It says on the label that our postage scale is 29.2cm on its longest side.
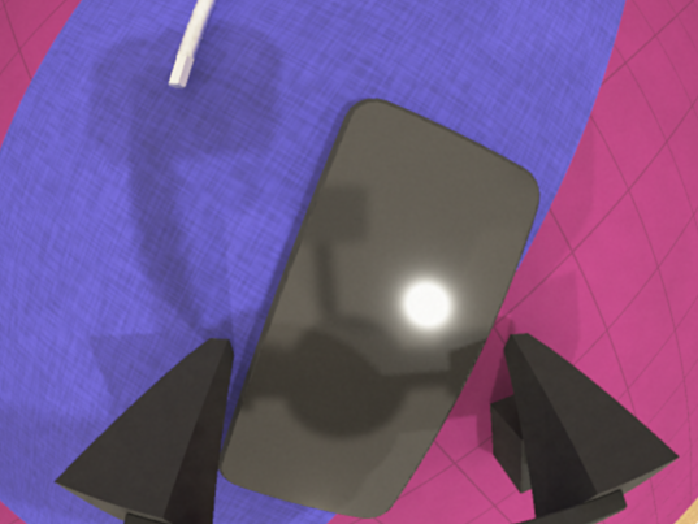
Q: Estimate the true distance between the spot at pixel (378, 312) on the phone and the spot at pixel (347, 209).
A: 3.2cm
